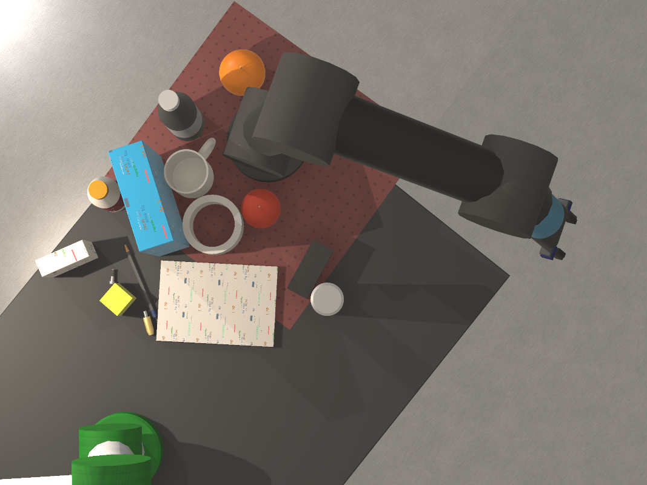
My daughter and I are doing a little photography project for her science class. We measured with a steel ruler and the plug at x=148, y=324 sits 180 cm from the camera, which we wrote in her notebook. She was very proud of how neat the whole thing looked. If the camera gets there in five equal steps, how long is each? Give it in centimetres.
36 cm

